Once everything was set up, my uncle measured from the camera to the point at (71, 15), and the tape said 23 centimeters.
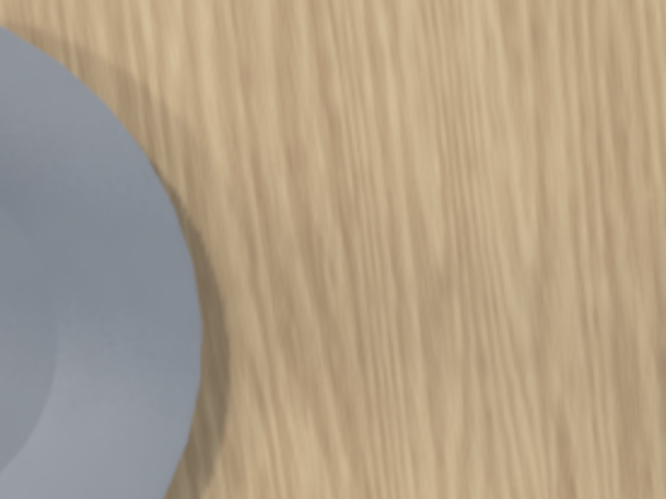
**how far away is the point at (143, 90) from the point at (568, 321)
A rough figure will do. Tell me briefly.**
It comes to 13 centimeters.

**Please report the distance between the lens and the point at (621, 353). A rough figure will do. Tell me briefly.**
Depth: 26 centimeters.

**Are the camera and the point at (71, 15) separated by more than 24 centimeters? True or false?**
False.

